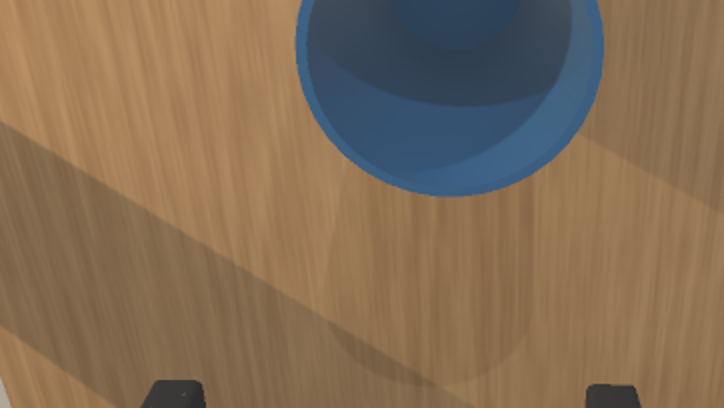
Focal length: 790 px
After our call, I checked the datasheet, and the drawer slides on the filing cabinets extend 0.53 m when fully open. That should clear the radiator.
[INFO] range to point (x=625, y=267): 0.34 m.
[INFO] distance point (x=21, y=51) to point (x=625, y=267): 0.27 m.
